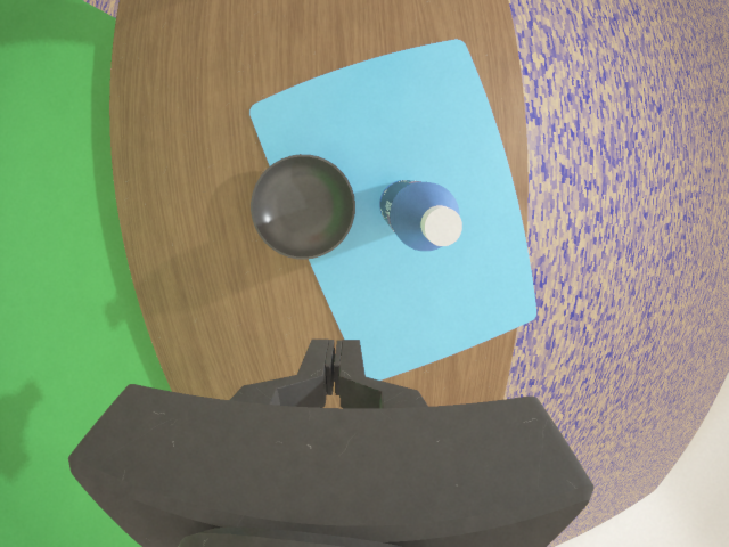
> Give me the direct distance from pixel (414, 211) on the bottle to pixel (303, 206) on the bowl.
7.1 in
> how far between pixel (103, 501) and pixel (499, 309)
19.4 in
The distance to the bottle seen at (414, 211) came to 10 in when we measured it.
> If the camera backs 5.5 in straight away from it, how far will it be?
15.5 in
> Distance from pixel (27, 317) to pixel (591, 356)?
81.7 in
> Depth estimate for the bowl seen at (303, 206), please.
15.2 in
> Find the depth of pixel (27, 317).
9.1 in
